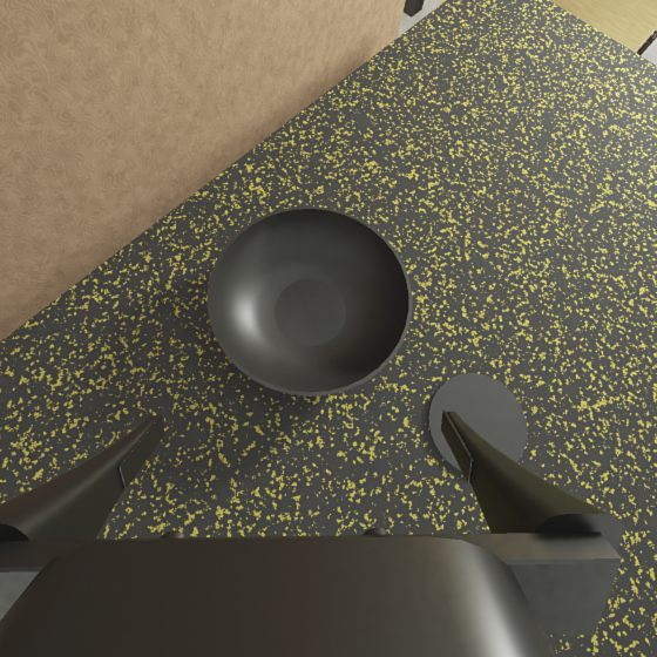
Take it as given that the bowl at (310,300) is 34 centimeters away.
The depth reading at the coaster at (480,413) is 31.8 centimeters.
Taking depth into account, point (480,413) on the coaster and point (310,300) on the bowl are 19.3 centimeters apart.
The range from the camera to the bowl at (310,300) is 34 centimeters.
